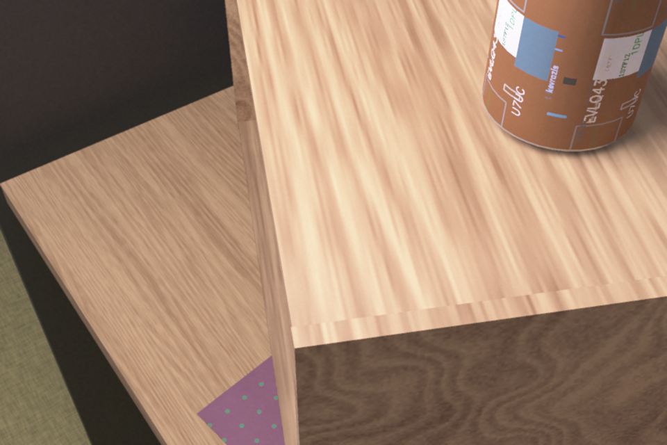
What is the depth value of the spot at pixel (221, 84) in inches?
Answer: Roughly 37in.
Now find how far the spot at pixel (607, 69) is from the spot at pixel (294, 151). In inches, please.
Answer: Roughly 6in.
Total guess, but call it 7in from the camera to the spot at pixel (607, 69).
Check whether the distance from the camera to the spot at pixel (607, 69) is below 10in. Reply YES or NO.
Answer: NO.
